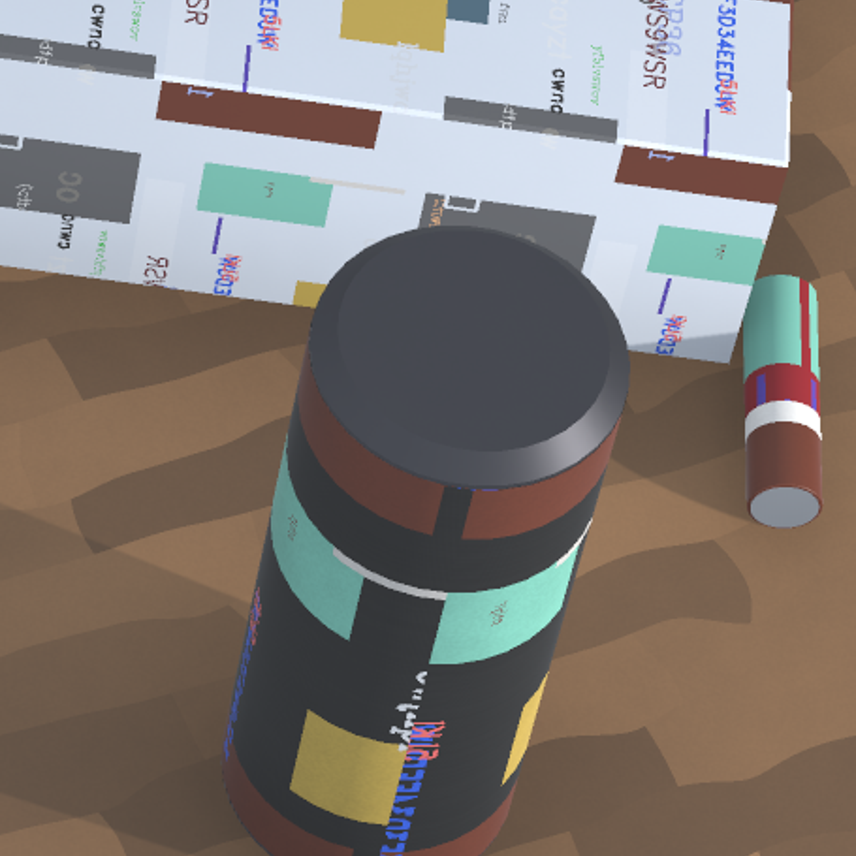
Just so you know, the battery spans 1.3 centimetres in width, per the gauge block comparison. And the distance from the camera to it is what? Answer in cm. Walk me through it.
Real size ~ 1.3 cm (your figure)
Endpoints: (746, 402), (819, 400)
Size in pixels = sqrt((819 - 746)**2 + (402 - 400)**2) = 73 px
Focal length ~ 6170 px
Distance from the camera = focal length * real size / size in pixels = 6170 * 1.3 / 73 = 109.9 cm
